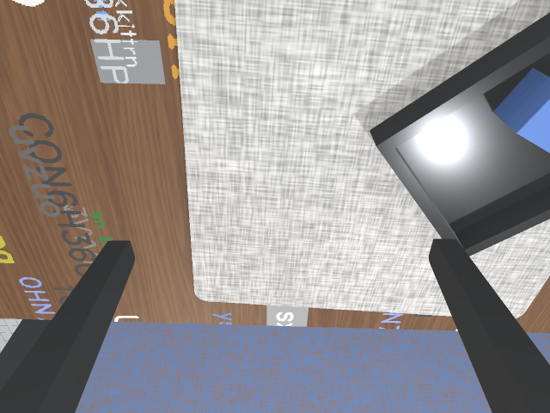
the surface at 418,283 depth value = 0.331 m.
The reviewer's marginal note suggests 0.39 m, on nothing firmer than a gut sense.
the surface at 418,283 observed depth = 0.331 m.
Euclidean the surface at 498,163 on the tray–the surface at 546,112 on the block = 0.056 m.
